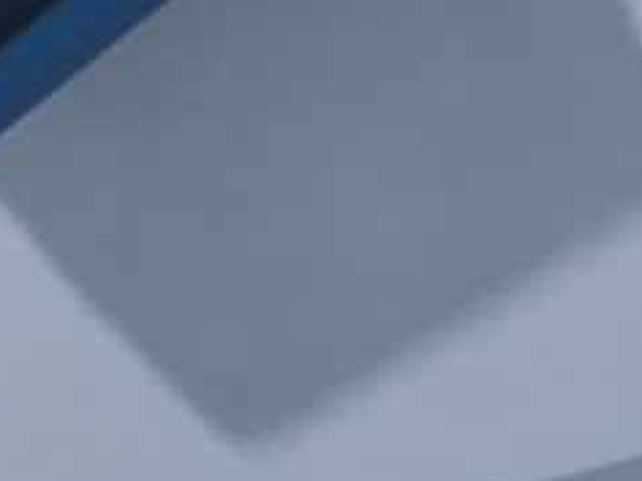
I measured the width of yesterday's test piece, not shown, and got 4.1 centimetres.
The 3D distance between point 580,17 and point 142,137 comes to 11.5 centimetres.
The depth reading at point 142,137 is 20.6 centimetres.
